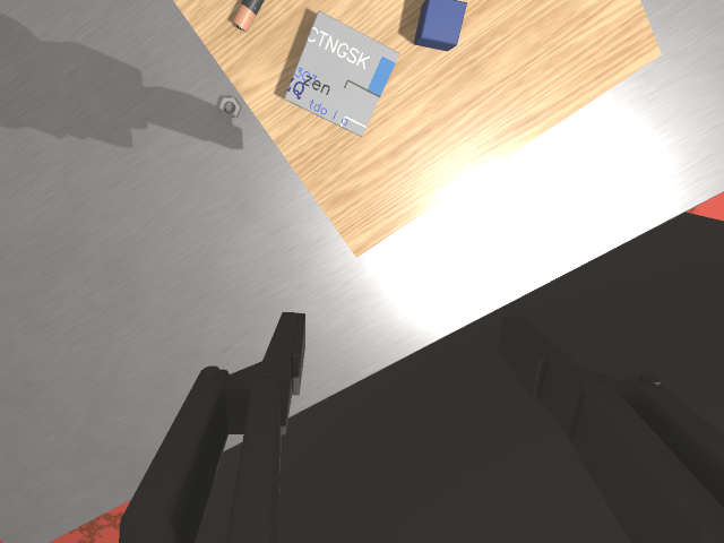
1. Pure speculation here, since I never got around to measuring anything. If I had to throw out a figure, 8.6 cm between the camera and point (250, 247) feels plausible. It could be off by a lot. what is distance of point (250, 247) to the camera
Roughly 41.2 cm from the viewpoint.
